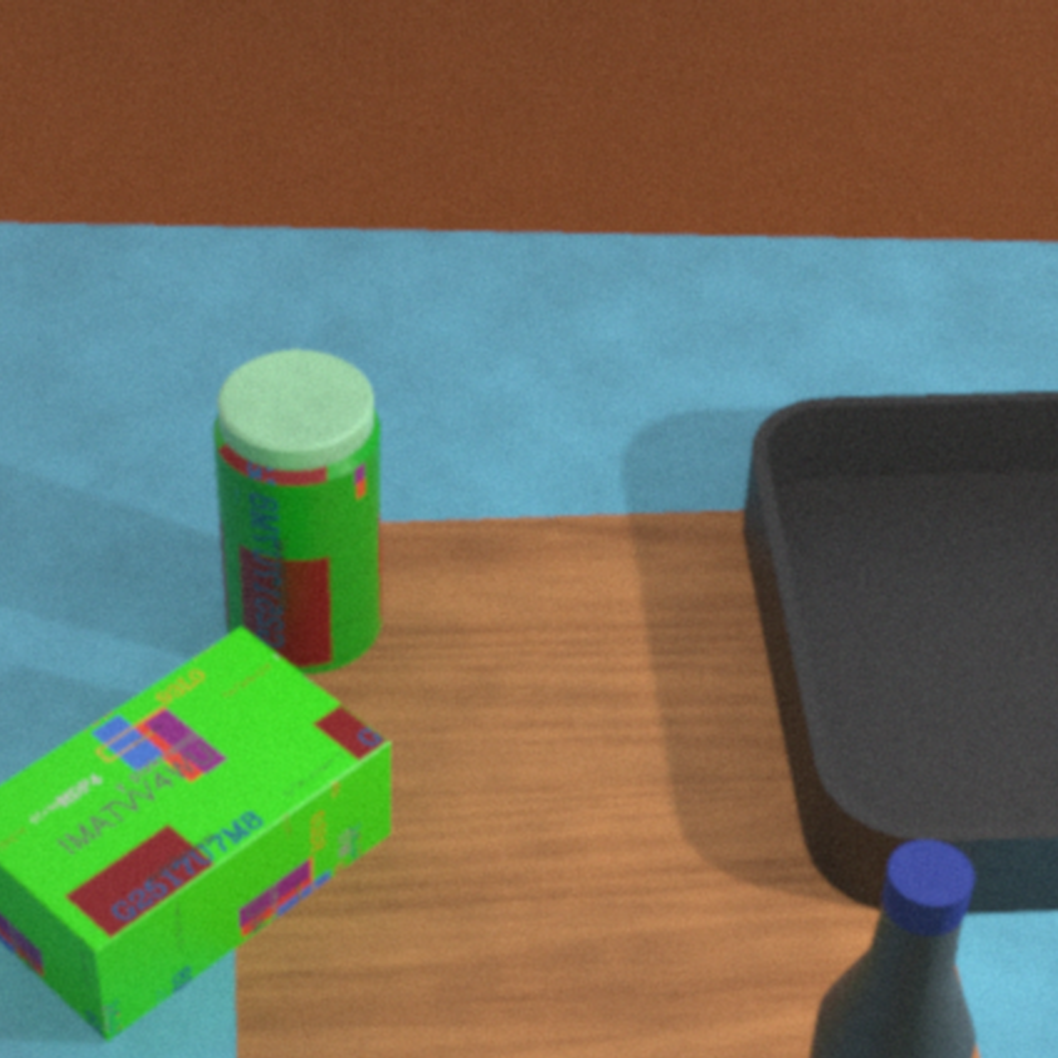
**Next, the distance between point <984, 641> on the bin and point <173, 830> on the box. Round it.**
44 cm

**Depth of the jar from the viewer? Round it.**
121 cm

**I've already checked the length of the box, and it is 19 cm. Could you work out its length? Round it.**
19 cm

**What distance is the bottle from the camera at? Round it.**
96 cm

